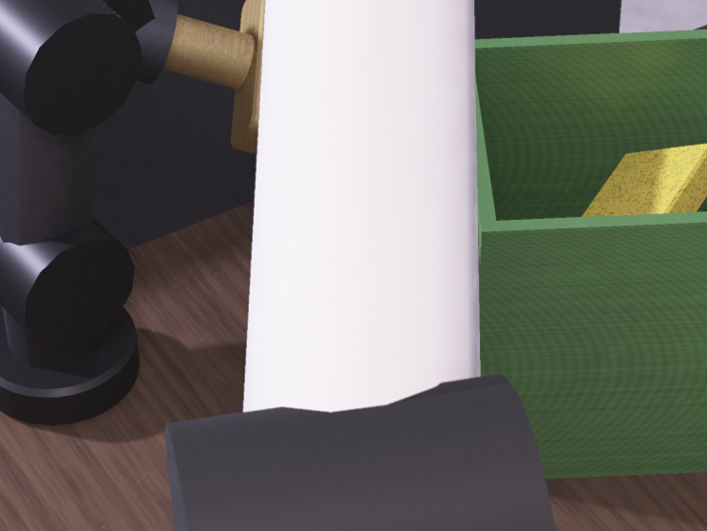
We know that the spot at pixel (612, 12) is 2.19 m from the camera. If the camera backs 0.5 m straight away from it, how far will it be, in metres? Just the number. 2.69
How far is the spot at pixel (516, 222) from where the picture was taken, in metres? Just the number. 1.45
